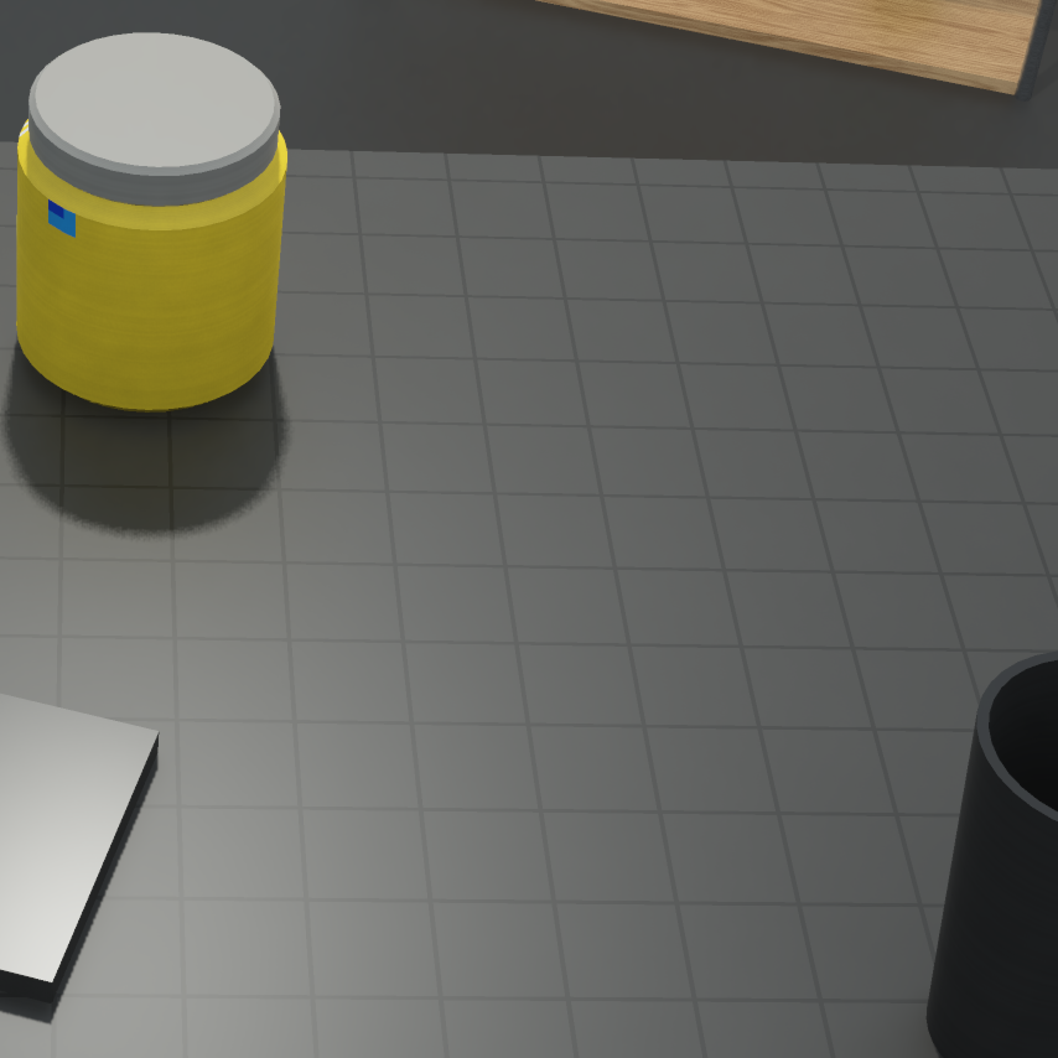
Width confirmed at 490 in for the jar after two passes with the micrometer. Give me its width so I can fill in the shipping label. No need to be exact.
That 490 in doesn't fit this picture. I'd estimate 3 in.

